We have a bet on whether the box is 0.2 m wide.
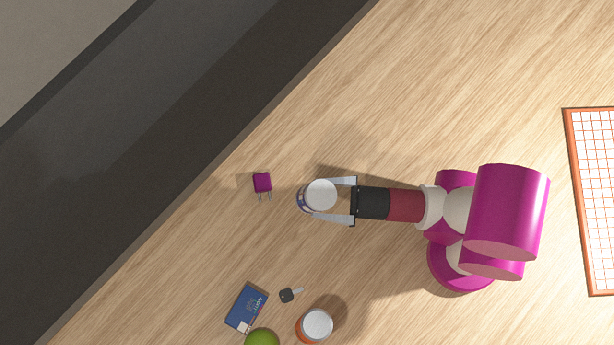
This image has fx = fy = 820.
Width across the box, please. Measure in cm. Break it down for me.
Depth ≈ 141.4 cm
Opposite edges: (235, 303), (257, 316)
Size in the image = √((257 − 235)² + (316 − 303)²) = 26 px
Physical size = depth × size in the image / focal length = 141.4 × 26 / 820 = 4.5 cm
